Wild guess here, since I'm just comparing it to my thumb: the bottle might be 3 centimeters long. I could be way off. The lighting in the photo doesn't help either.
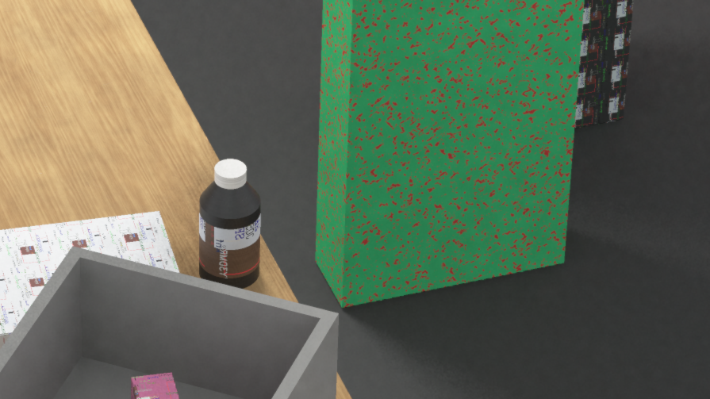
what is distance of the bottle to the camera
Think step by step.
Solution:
Actual size ≈ 12.5 cm
Edges: (230, 159), (230, 285)
Size in the image = 285 - 159 = 126 px
Focal length ≈ 4130 px
Distance from the camera = focal length × actual size / size in the image = 4130 × 12.5 / 126 = 409.7 cm
